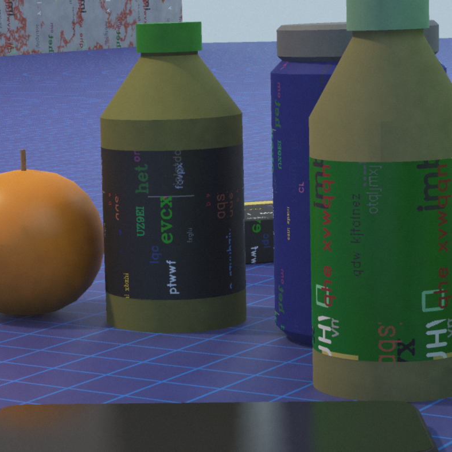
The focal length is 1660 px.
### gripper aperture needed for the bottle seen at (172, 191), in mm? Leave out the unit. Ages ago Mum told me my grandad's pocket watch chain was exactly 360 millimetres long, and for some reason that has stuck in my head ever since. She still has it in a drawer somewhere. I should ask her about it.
64

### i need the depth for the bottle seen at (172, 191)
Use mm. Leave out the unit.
736

